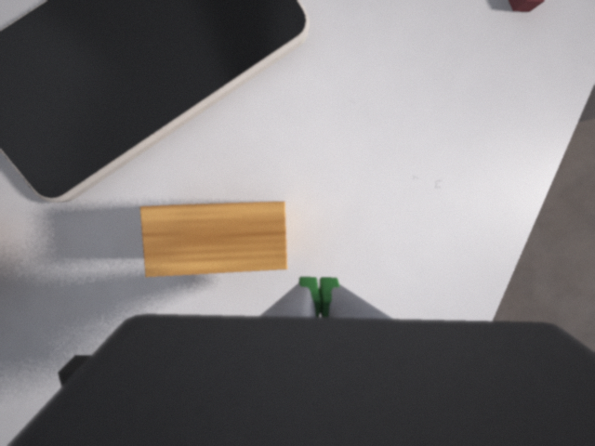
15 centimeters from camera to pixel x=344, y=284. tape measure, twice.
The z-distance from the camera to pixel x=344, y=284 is 15 centimeters.
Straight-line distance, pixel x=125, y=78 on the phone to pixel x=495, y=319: 67 centimeters.
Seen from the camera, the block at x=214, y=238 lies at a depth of 11 centimeters.
